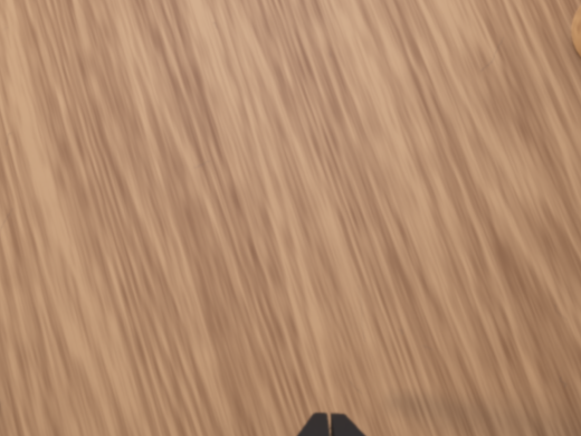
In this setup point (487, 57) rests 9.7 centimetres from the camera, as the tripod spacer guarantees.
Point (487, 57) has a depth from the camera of 9.7 centimetres.
